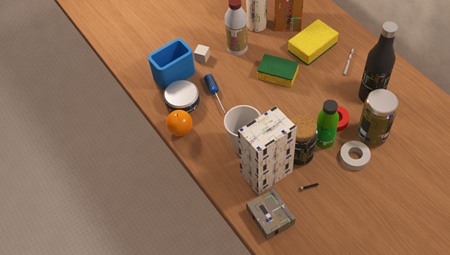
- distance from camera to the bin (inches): 50.8
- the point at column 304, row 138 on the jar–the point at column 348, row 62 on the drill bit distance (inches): 13.2
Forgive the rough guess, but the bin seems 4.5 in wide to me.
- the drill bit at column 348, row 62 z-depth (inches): 52.7
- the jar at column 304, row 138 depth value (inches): 43.4
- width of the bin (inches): 4.3
